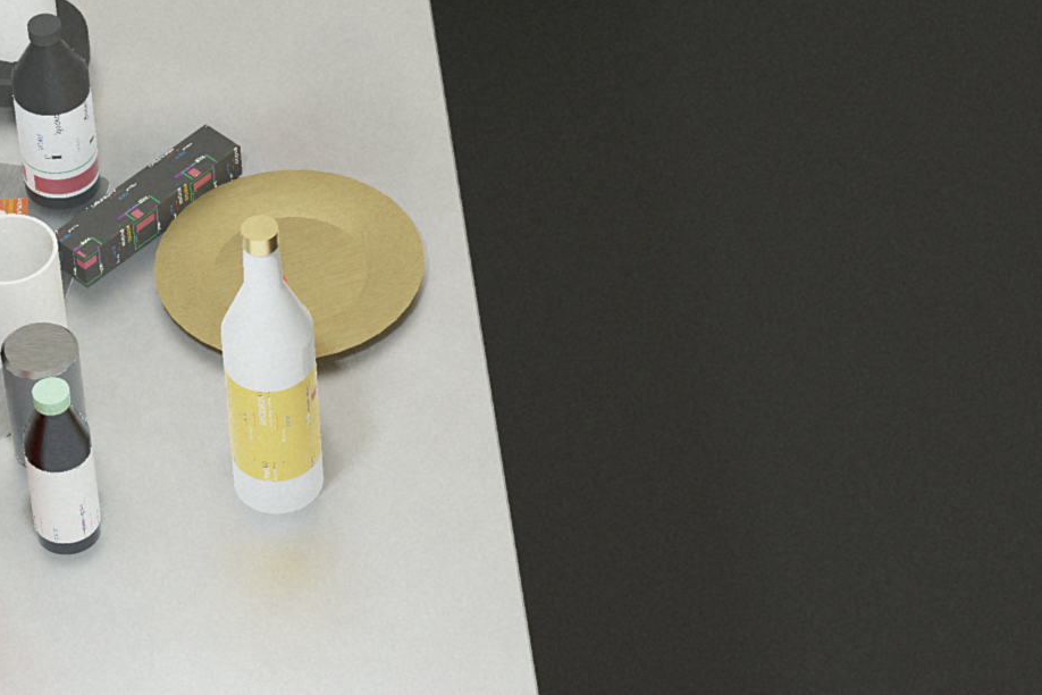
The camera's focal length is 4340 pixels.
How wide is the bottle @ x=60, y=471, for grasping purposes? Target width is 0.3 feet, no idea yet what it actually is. 0.2 feet
